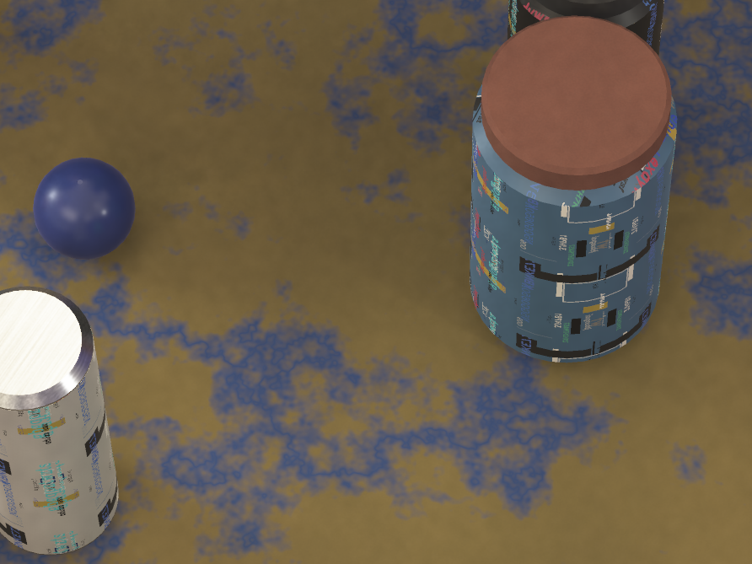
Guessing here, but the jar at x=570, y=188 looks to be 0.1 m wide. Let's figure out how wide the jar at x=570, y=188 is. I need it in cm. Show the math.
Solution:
Depth ≈ 141.1 cm
Endpoints: (471, 187), (669, 191)
Span in pixels = √((669 - 471)² + (191 - 187)²) = 198 px
Focal length ≈ 3620 px
Real span = depth · span in pixels / focal length = 141.1 · 198 / 3620 = 7.7 cm
